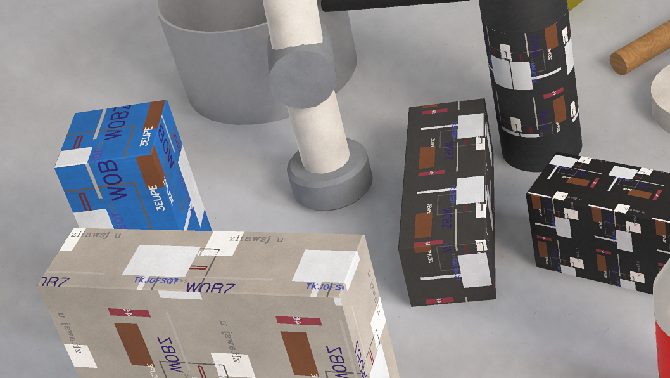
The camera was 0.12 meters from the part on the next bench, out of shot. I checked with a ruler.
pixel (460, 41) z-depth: 1.372 meters
